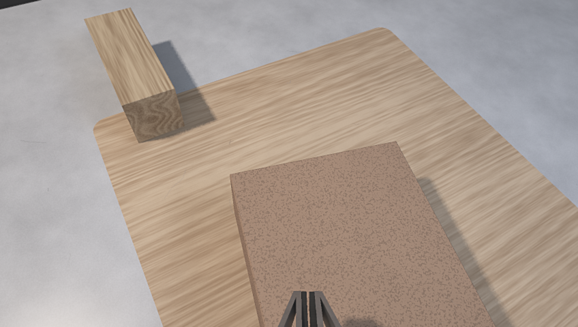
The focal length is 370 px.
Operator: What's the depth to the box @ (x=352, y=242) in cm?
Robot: 20.2 centimeters
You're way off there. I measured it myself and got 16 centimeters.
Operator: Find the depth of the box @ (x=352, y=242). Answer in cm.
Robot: 16 centimeters
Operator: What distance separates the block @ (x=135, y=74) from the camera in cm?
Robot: 21.6 centimeters
